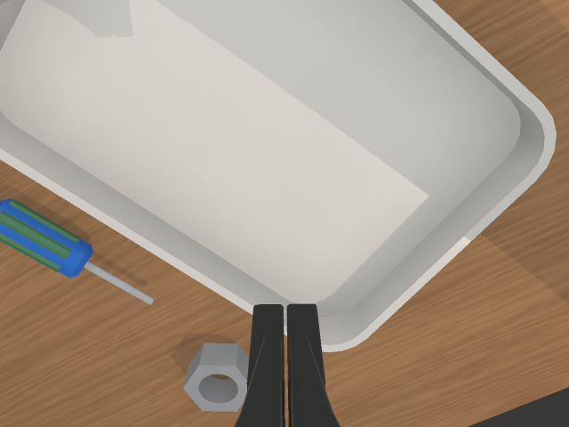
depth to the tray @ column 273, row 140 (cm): 26
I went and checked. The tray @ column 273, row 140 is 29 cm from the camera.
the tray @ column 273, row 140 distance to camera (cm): 29
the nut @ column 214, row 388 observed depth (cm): 37
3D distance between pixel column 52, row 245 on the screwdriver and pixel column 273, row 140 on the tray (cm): 15
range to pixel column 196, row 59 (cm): 27
